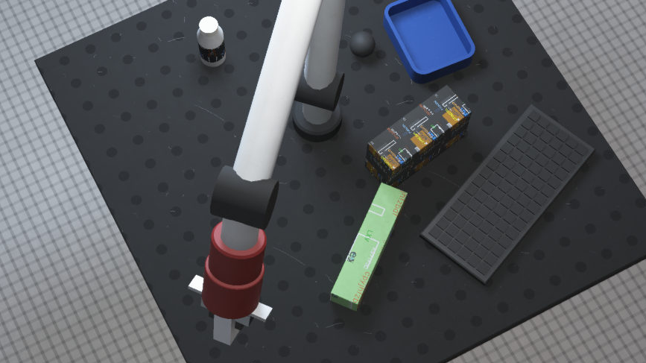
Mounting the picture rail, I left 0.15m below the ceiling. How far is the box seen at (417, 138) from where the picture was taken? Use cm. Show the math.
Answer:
True span ~ 18.2 cm
Opposite edges: (371, 173), (463, 103)
Apparent span = sqrt((463 - 371)**2 + (173 - 103)**2) = 116 px
Focal length ~ 1130 px
Distance = focal length * true span / apparent span = 1130 * 18.2 / 116 = 177.3 cm
